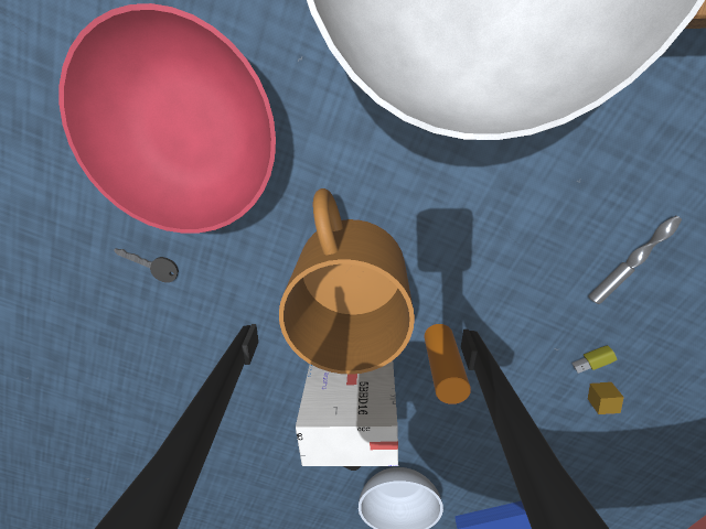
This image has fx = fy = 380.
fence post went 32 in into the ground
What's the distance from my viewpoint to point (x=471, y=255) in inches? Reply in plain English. The depth of point (x=471, y=255) is 12.4 in.
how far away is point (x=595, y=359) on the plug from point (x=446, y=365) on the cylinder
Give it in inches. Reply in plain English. Straight-line distance, point (x=446, y=365) on the cylinder to point (x=595, y=359) on the plug: 5.9 in.
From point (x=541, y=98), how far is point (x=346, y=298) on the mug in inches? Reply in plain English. In the real scene, point (x=346, y=298) on the mug and point (x=541, y=98) are separated by 8 in, point to point.
